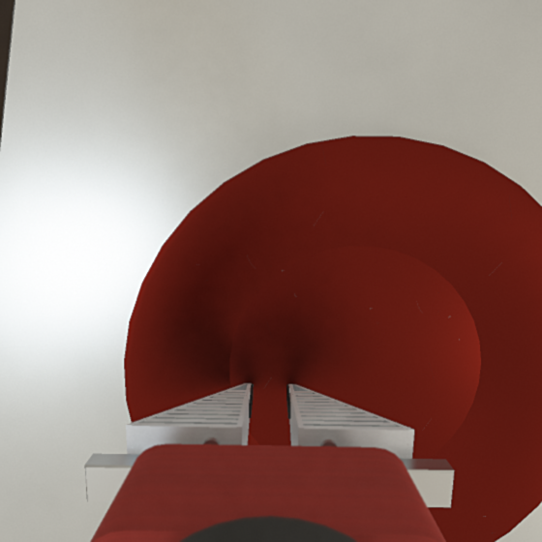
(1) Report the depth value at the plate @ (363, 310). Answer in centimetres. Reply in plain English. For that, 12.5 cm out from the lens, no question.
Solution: 12.5 cm.
